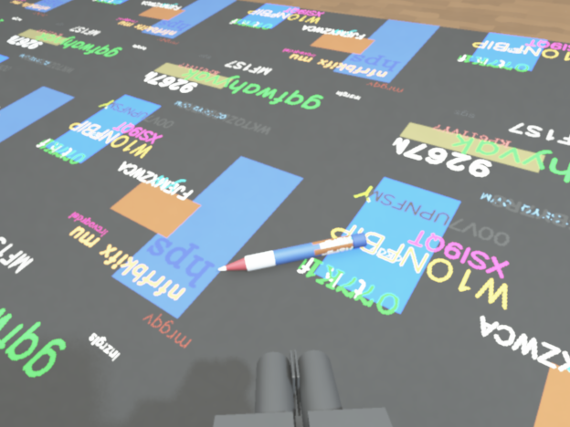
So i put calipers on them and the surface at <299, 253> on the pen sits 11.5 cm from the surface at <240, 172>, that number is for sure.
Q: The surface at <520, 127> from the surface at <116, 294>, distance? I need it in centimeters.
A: 36.3 cm
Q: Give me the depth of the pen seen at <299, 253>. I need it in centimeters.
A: 28.8 cm
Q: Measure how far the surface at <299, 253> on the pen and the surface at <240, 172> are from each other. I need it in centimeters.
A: 11.5 cm
